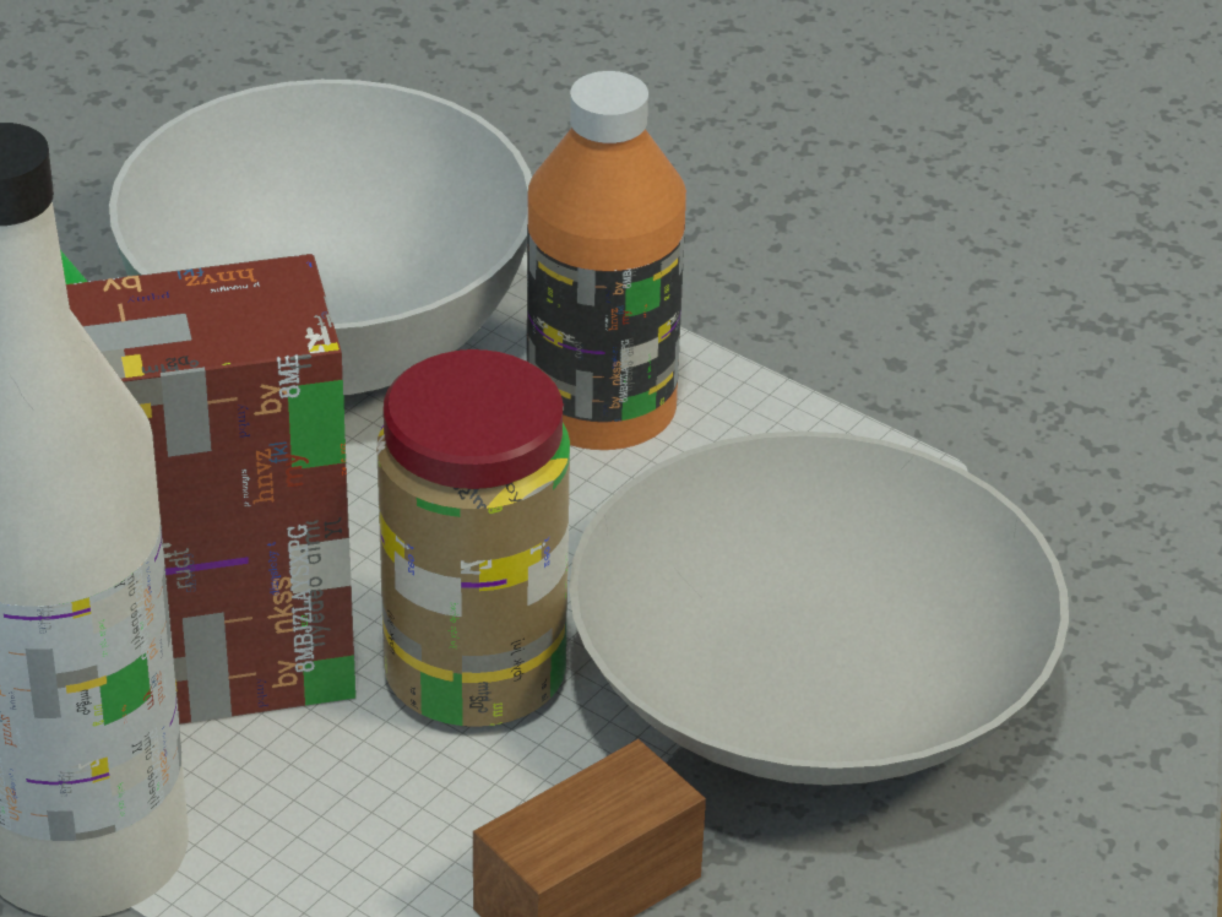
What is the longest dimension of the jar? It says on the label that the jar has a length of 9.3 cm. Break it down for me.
Actual span ≈ 9.3 cm (your figure)
There's nothing to calculate: the length is 9.3 cm.
